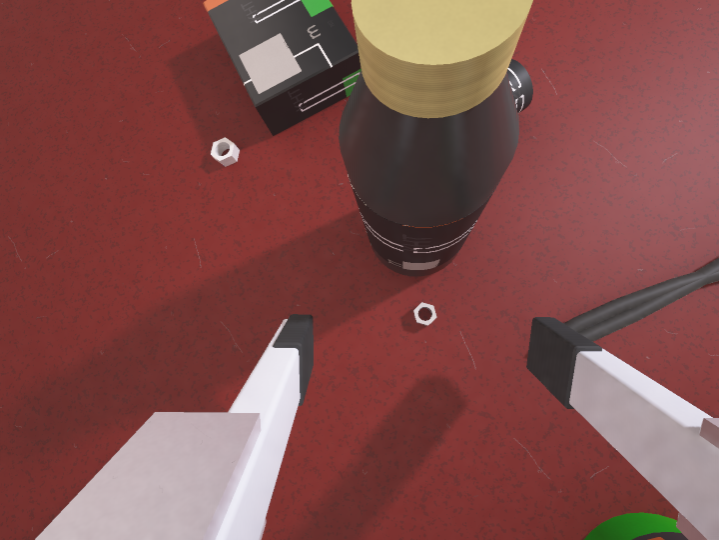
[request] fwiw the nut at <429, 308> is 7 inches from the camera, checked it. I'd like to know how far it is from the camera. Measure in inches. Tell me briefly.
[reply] The nut at <429, 308> has a depth from the camera of 7 inches.
